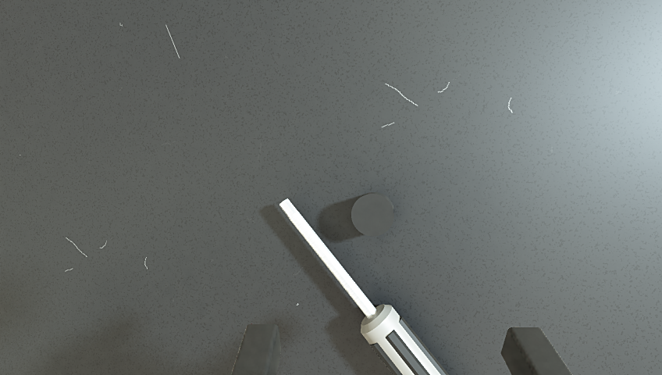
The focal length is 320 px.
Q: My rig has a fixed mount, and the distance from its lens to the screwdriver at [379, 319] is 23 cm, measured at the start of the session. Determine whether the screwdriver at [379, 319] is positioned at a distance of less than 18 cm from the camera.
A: No
